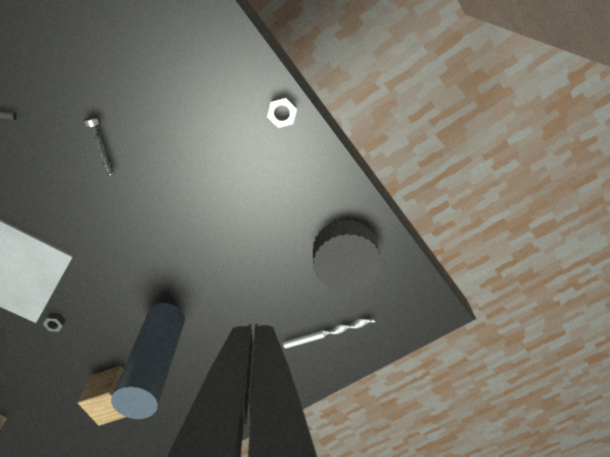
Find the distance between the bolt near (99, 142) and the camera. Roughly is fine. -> 31 centimeters
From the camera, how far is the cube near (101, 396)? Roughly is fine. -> 39 centimeters
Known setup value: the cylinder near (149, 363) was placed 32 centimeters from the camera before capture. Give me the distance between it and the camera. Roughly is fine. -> 32 centimeters
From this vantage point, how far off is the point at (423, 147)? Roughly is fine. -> 117 centimeters
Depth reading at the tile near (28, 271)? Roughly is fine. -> 36 centimeters
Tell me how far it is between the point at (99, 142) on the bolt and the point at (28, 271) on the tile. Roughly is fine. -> 13 centimeters
